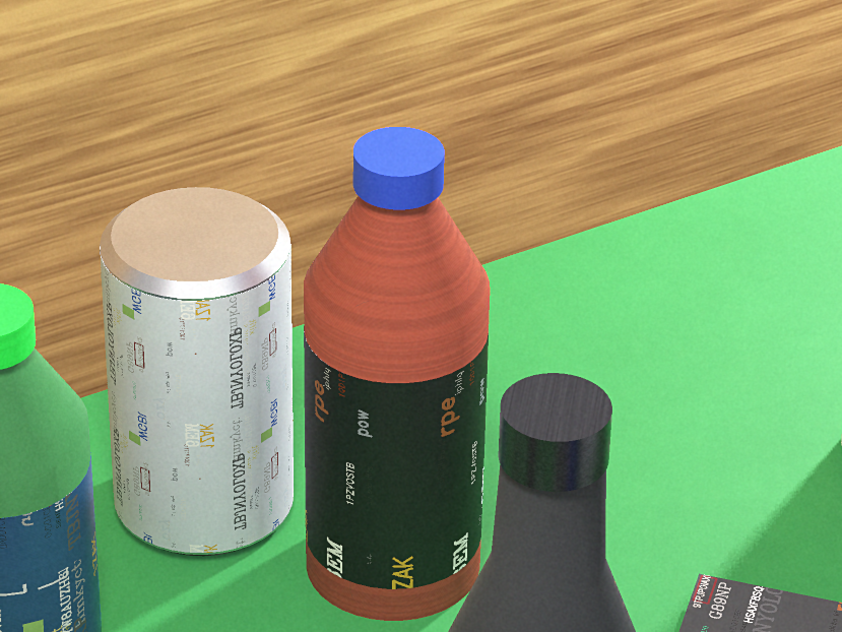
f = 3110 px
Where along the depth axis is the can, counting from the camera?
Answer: That's 1073 millimeters.
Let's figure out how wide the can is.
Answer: Around 65 millimeters across.
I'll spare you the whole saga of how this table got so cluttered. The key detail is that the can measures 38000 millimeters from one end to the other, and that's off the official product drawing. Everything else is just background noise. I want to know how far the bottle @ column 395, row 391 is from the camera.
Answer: I'd say 1043 millimeters.
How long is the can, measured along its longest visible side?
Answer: That 38000 millimeters doesn't fit this picture. I'd estimate 134 millimeters.
